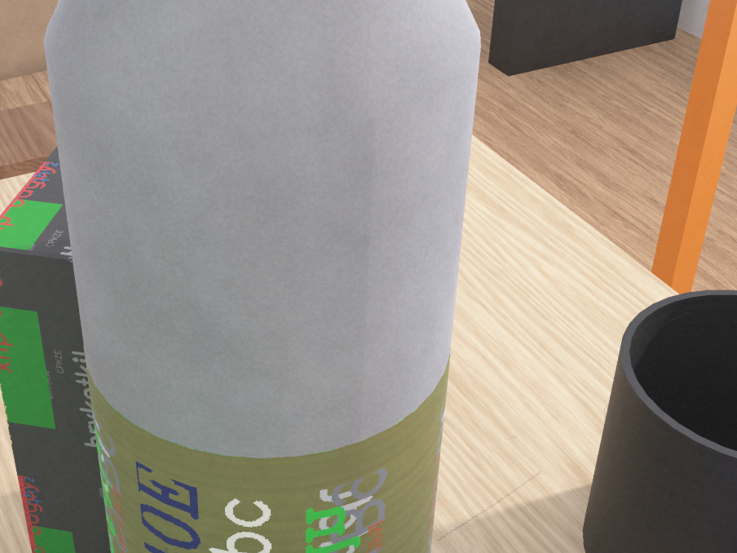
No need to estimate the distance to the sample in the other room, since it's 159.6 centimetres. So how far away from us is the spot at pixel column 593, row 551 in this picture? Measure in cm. Approximately 41.8 centimetres.
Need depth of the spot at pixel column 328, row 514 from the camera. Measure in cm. Approximately 25.5 centimetres.
